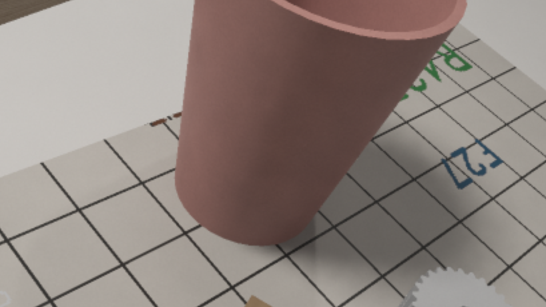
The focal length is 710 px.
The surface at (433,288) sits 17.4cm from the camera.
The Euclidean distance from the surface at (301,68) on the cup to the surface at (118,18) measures 12.2cm.
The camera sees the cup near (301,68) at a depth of 13.9cm.
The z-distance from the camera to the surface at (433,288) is 17.4cm.
